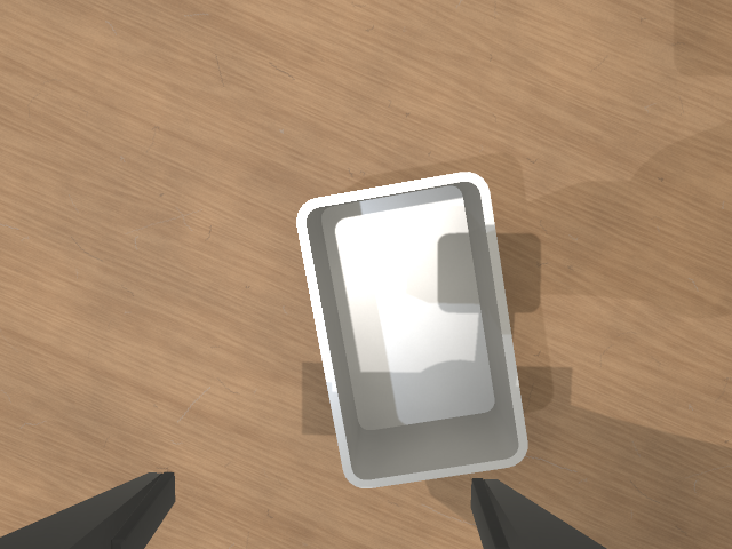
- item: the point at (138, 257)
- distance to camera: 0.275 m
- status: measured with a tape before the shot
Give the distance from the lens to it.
0.275 m
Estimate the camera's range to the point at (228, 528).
0.289 m
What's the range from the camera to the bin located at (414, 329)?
0.271 m
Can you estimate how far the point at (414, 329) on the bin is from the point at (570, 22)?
0.149 m
